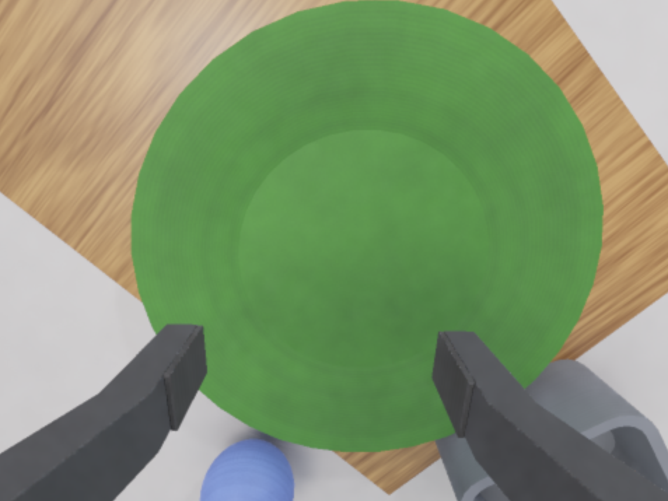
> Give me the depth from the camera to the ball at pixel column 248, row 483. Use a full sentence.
In camera coordinates, the ball at pixel column 248, row 483 has a depth of 19.3 centimeters.
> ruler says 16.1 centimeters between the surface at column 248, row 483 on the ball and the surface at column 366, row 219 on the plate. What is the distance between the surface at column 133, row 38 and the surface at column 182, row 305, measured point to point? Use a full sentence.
The segment joining the surface at column 133, row 38 and the surface at column 182, row 305 has a length of 13.6 centimeters.
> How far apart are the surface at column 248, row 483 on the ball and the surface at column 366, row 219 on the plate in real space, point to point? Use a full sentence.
As the crow flies, the surface at column 248, row 483 on the ball to the surface at column 366, row 219 on the plate is 16.1 centimeters.
